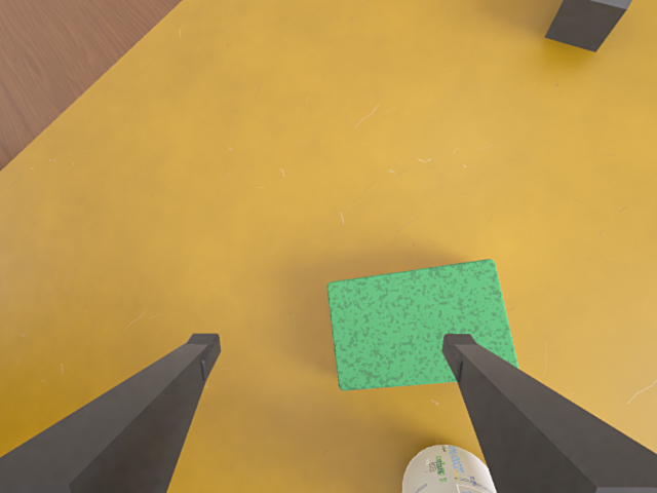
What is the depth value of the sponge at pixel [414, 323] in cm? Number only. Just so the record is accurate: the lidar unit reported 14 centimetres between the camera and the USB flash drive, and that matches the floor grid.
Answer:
19.4
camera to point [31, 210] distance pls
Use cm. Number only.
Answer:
30.8
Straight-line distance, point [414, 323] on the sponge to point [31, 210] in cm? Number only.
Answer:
34.8
